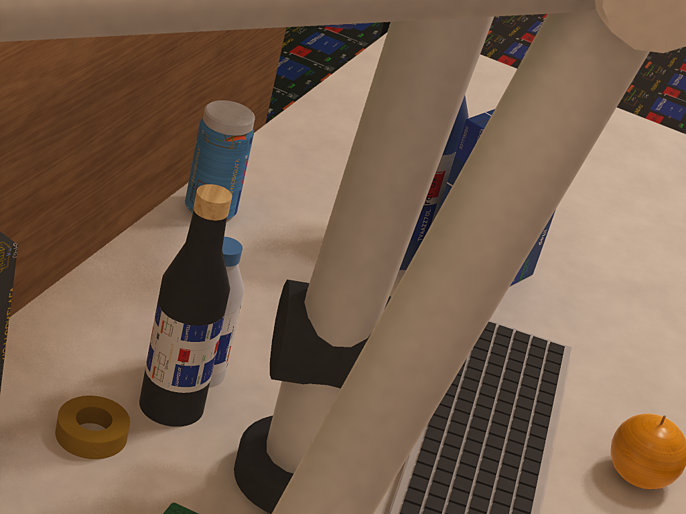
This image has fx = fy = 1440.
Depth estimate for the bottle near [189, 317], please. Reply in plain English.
Seen from the camera, the bottle near [189, 317] lies at a depth of 48.7 in.
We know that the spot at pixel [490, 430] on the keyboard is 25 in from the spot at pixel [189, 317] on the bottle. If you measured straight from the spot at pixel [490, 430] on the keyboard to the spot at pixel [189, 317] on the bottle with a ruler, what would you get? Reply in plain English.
From the spot at pixel [490, 430] on the keyboard to the spot at pixel [189, 317] on the bottle it is 25 in.
